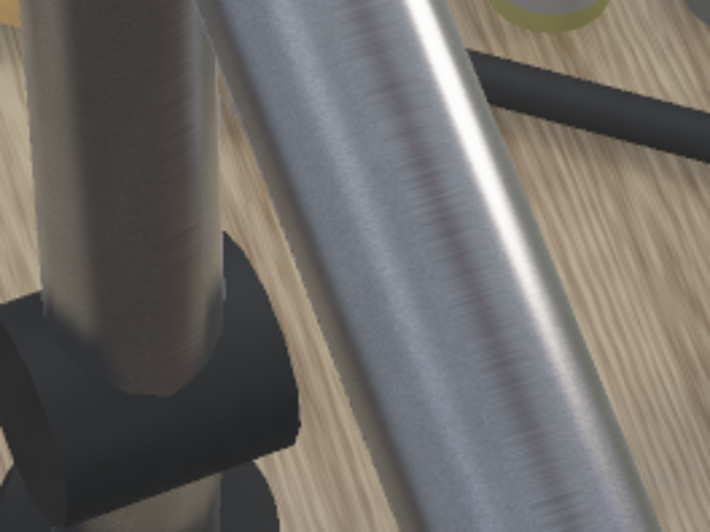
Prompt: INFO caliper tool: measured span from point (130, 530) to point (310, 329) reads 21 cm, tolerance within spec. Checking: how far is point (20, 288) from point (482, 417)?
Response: Approximately 76 cm.

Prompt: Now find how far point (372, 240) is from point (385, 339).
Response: Approximately 3 cm.

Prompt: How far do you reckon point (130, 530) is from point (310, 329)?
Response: 21 cm.

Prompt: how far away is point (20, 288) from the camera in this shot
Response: Approximately 205 cm.

